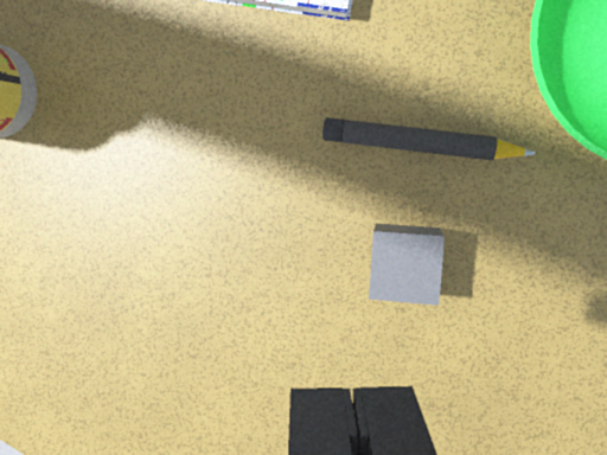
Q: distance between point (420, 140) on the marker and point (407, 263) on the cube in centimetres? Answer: 6.6 cm
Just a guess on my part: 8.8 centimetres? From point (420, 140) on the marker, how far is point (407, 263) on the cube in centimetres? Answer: 6.6 cm
